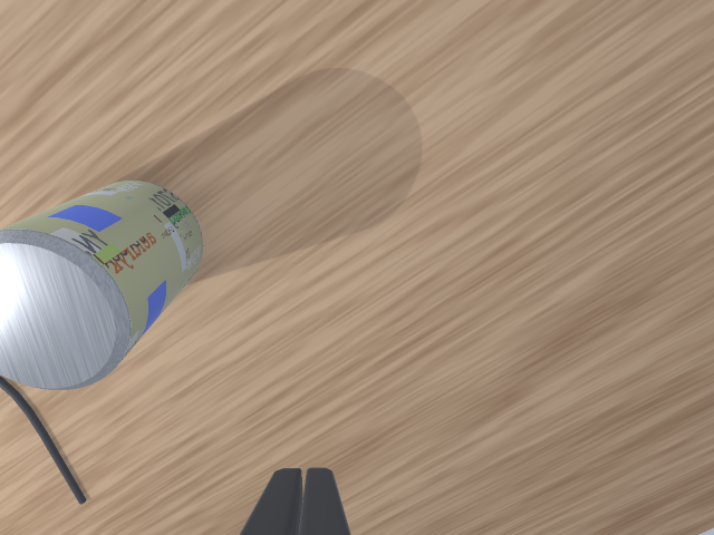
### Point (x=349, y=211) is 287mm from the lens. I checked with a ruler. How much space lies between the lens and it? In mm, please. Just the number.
287

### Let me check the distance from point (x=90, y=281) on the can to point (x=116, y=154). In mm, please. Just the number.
121

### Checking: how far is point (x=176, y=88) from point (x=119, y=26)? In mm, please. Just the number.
41

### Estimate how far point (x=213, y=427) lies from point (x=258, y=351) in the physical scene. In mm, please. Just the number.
75

